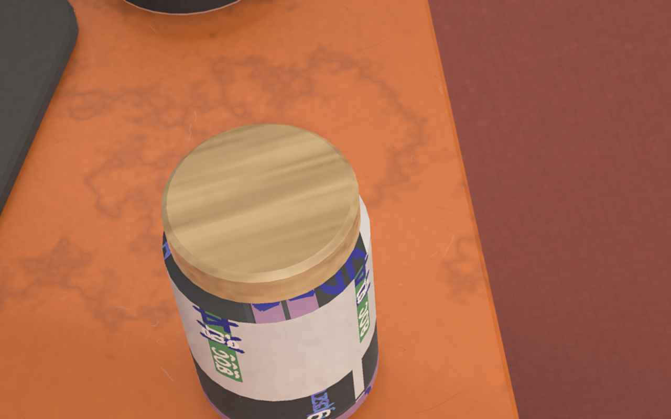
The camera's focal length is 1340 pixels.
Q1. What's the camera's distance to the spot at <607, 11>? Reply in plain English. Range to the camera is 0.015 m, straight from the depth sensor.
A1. Roughly 1.436 m. The 0.015 m figure must have the wrong number or unit.

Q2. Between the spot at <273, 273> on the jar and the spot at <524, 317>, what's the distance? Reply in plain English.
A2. 0.862 m or so.

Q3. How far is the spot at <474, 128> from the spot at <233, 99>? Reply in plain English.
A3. 0.819 m

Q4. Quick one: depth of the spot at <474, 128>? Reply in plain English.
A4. 1.351 m.

